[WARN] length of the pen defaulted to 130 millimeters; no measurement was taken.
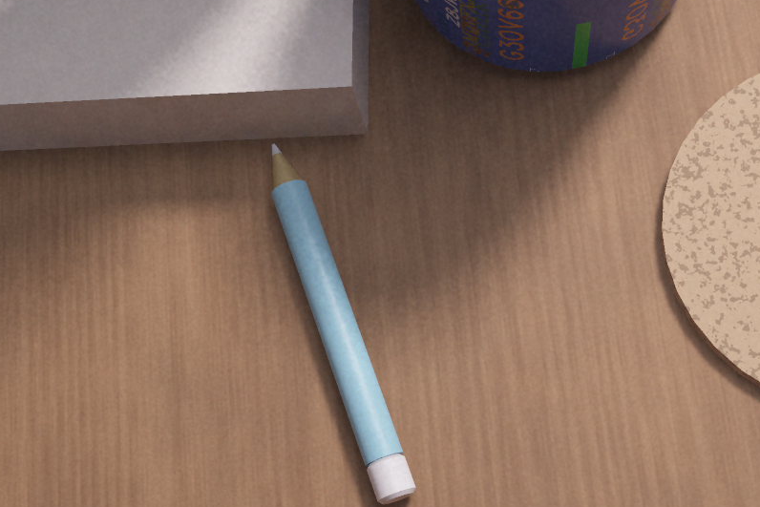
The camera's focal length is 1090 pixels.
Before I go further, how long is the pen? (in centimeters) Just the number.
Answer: 10.1
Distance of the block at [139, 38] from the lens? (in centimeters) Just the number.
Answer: 28.4
